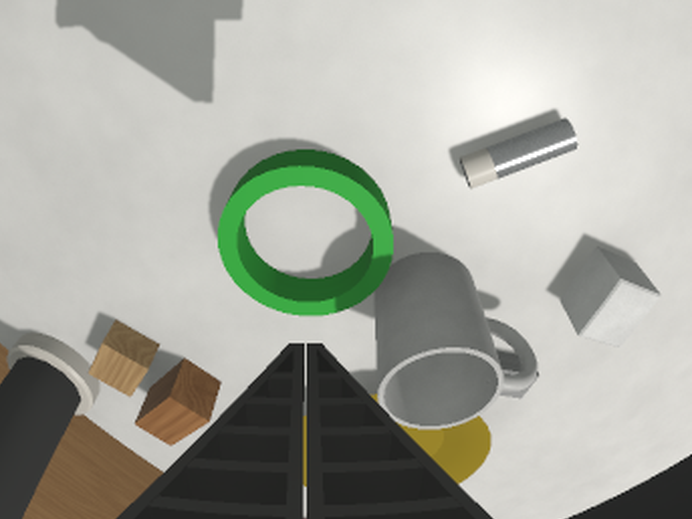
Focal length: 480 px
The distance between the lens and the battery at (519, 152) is 9.3 inches.
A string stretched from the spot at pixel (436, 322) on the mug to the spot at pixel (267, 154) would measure 5 inches.
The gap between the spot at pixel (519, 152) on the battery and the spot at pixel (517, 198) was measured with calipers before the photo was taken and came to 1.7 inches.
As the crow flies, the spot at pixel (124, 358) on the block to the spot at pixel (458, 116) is 11.4 inches.
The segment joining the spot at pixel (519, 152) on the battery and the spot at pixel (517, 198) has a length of 1.7 inches.
